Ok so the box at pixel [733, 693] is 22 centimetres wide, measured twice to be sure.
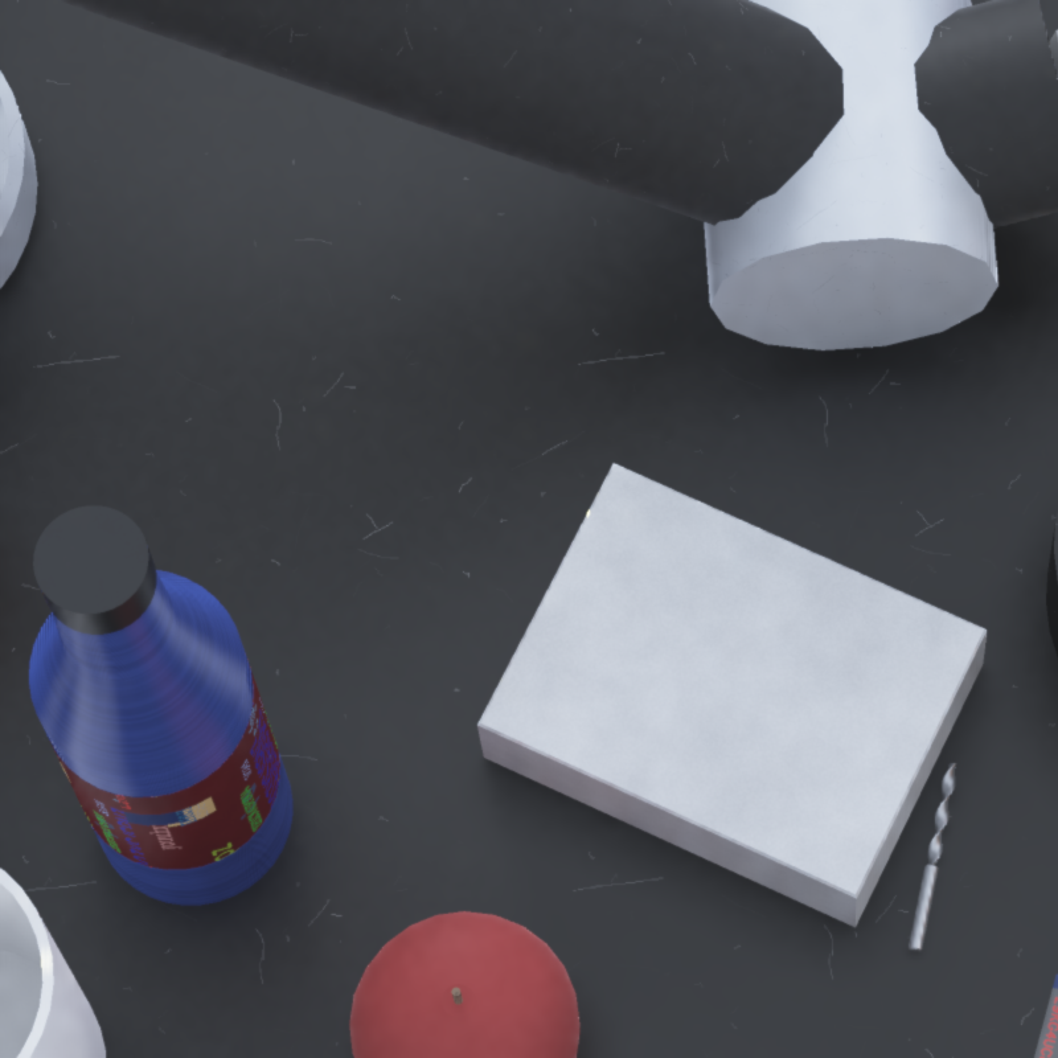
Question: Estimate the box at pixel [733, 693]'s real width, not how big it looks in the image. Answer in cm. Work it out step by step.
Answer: Physical span = 22.0 cm (your figure)
No estimate is needed, so the answer is 22.0 cm.
